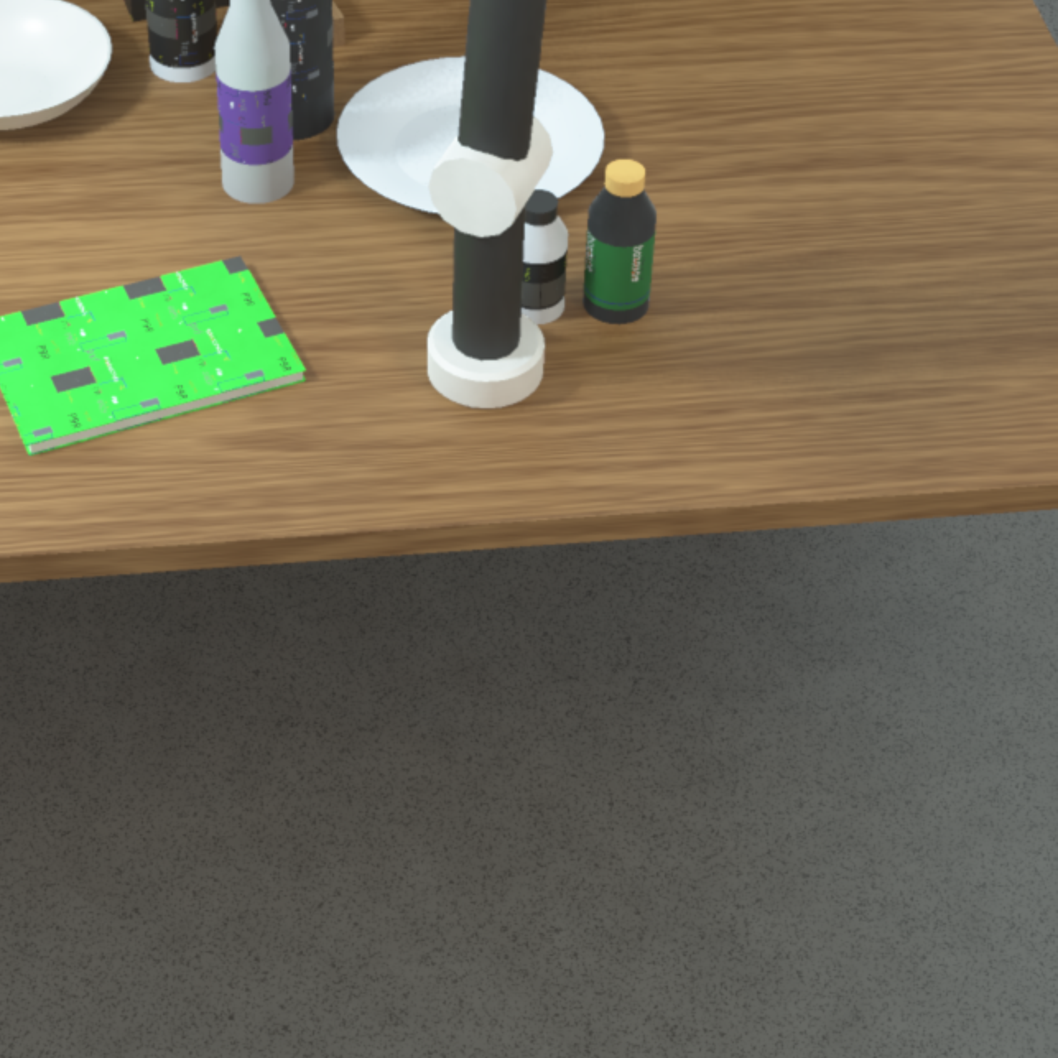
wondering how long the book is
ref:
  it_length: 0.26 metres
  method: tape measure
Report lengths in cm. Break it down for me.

Physical size ≈ 26.0 cm, as given
So the length is 26.0 cm.
